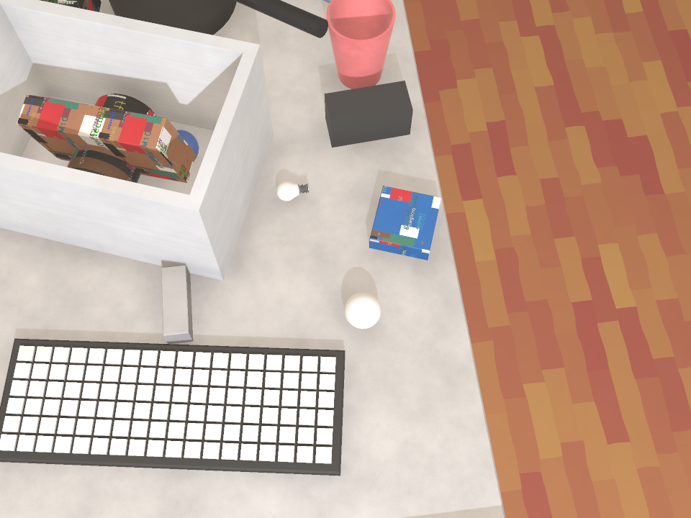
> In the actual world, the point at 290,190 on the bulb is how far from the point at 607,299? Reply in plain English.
About 90.8 cm.
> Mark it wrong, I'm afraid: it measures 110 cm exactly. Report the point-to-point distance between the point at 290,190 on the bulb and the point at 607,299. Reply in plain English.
Straight line: 110 cm.
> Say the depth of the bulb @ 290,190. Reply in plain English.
115.5 cm.
